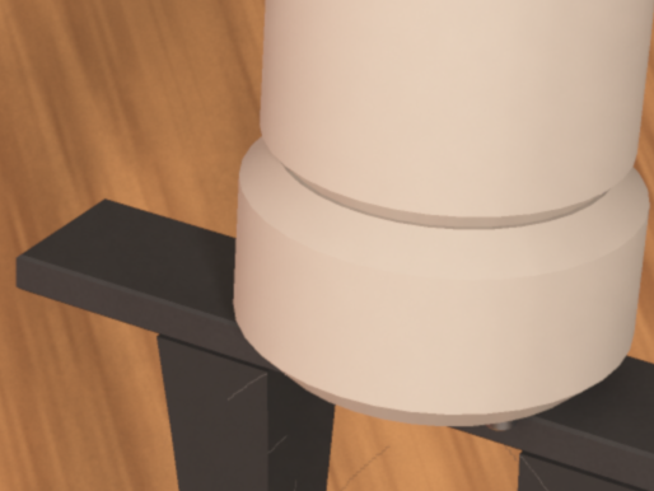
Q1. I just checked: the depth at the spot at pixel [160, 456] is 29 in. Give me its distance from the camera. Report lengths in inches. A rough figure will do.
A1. 29 in from the camera.

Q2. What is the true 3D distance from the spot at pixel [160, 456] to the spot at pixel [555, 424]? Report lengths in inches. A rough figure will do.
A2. 16 in

